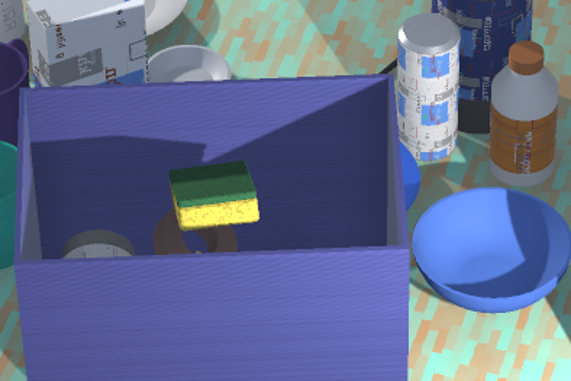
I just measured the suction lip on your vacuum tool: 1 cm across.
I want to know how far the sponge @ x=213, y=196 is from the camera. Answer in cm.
I'd estimate 246 cm.
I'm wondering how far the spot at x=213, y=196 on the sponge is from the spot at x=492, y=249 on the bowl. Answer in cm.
Roughly 34 cm.
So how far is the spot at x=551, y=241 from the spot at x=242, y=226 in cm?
Approximately 26 cm.
